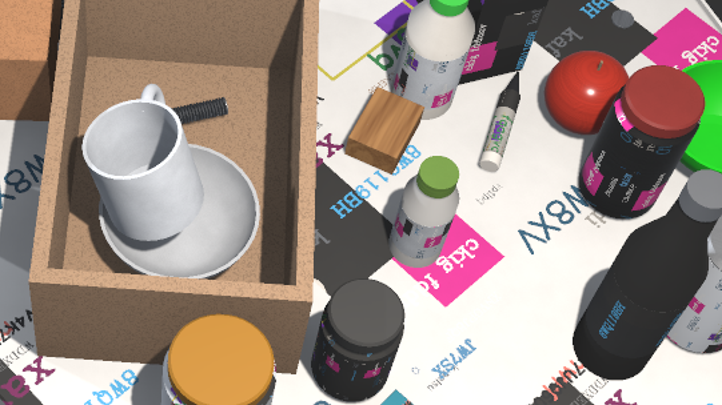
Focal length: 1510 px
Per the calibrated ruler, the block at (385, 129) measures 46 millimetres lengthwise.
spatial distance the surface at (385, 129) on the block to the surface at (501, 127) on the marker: 73 millimetres.
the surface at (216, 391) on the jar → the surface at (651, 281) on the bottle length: 225 millimetres.
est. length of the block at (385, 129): 46 millimetres.
